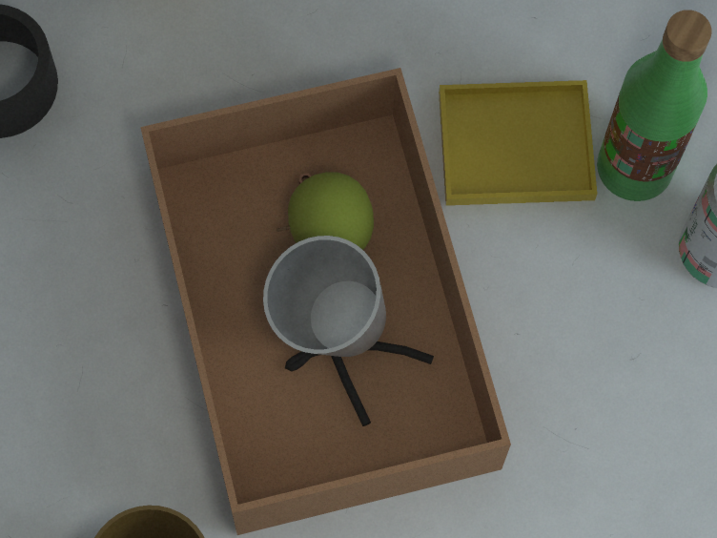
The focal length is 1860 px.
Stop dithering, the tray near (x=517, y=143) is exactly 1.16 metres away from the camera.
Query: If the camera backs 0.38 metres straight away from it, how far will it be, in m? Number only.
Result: 1.54
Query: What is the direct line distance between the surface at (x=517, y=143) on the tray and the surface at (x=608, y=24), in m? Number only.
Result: 0.1
